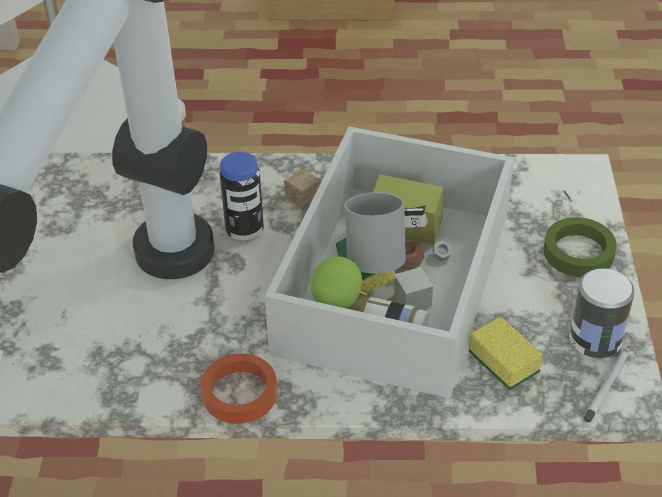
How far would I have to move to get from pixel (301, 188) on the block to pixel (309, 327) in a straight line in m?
0.33 metres
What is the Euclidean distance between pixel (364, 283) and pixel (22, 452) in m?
1.08 metres
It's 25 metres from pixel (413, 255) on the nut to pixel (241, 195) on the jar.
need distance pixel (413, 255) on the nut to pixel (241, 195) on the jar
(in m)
I think there's been a mix-up: it looks like 0.27 metres, not 25 metres.
